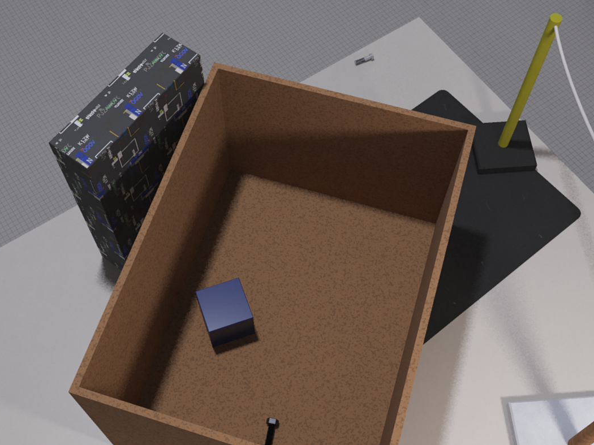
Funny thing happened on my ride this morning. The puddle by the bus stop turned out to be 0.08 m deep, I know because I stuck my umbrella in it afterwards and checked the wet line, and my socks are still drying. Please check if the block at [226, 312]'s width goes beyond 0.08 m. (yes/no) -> no
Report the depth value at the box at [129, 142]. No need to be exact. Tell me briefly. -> Roughly 0.85 m from the viewpoint.
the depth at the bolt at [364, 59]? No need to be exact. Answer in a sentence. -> The camera is 1.19 m from the bolt at [364, 59].
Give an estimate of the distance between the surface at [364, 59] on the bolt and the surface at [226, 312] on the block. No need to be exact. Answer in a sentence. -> My estimate is 0.46 m.
